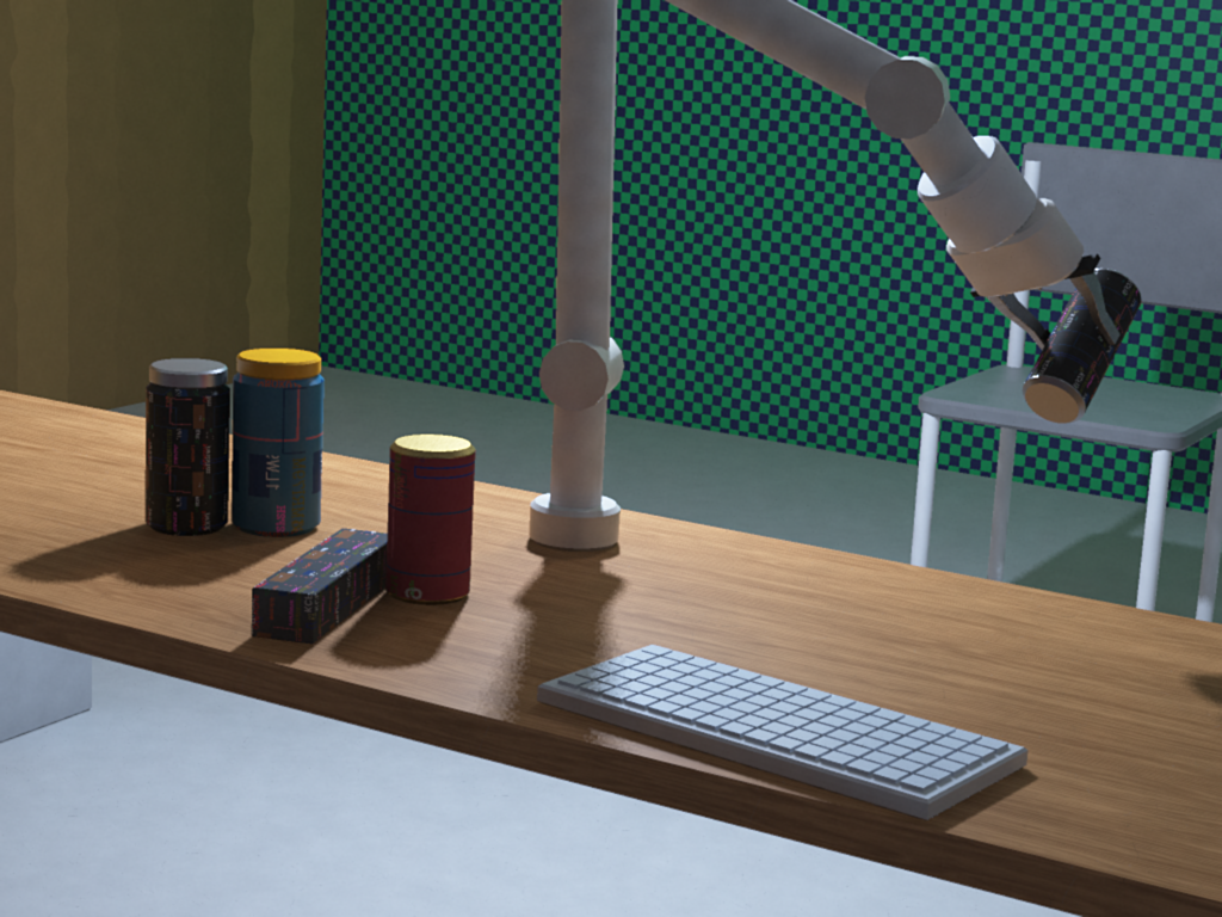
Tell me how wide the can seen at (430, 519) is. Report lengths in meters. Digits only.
0.06
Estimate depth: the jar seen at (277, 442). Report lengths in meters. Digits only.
1.86
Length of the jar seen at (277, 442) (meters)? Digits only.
0.16
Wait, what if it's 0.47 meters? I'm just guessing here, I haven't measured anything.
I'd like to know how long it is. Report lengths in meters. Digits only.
0.16
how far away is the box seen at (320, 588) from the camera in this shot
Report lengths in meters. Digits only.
1.61
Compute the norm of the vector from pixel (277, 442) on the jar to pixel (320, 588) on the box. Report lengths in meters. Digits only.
0.28
